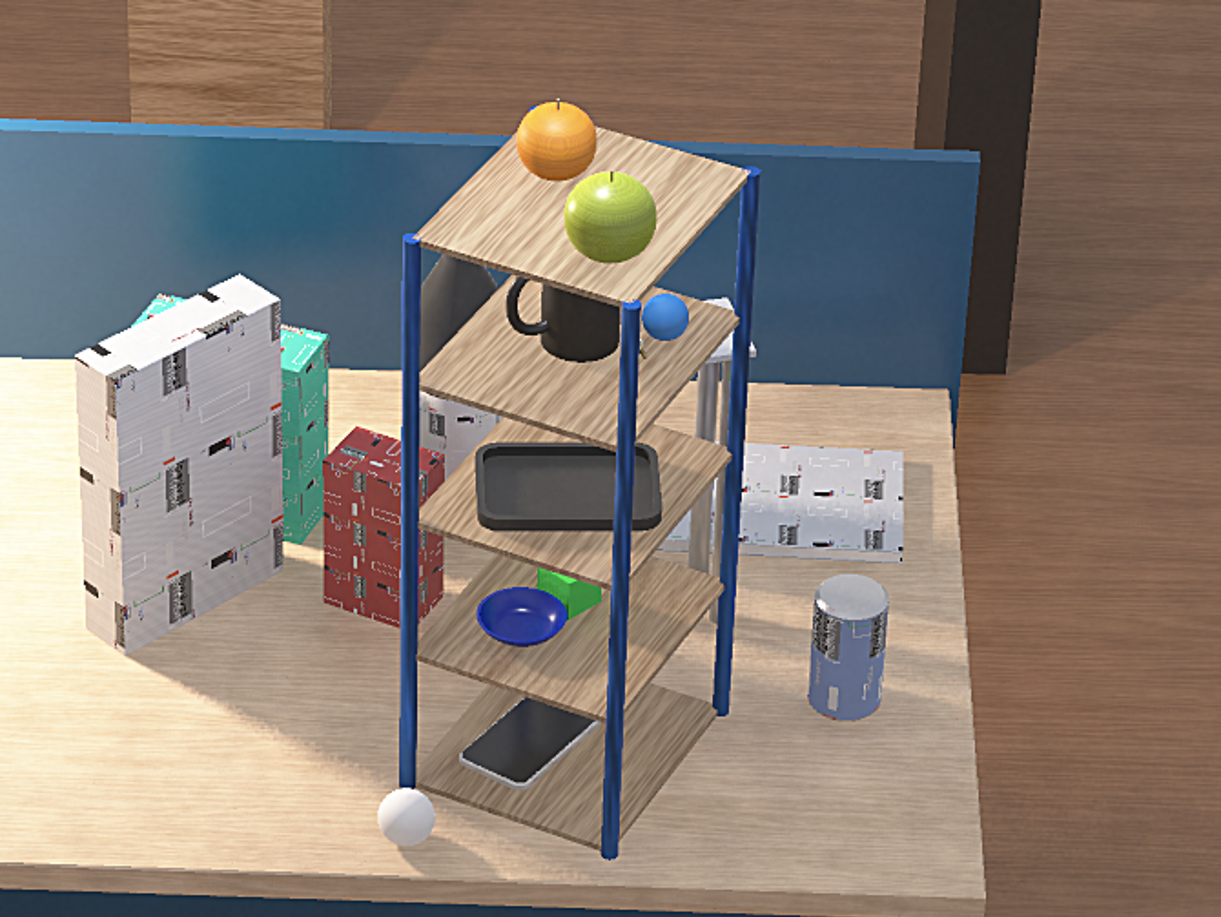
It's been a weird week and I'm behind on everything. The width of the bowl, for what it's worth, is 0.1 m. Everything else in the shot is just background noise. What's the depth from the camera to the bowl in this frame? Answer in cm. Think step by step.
Actual size ~ 10.0 cm (as stated)
Edges: (476, 617), (565, 617)
Apparent size = 565 - 476 = 89 px
Focal length ~ 4850 px
Depth = focal length * actual size / apparent size = 4850 * 10.0 / 89 = 544.9 cm
